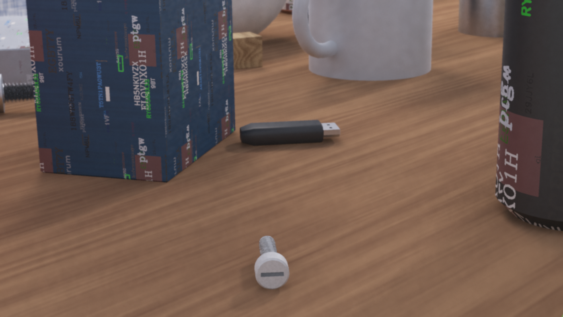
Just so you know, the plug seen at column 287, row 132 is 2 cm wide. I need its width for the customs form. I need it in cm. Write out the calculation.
Physical size = 2.0 cm, as given
There's nothing to calculate: the width is 2.0 cm.
